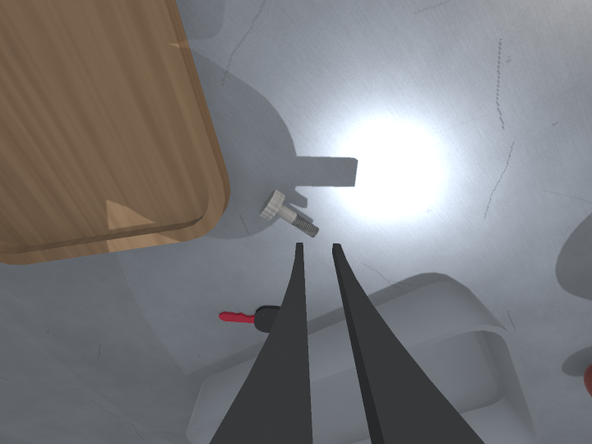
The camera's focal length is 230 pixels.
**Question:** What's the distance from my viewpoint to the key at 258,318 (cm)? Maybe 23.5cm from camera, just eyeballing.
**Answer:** 15 cm

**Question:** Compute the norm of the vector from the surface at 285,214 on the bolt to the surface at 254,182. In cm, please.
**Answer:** 2.2 cm

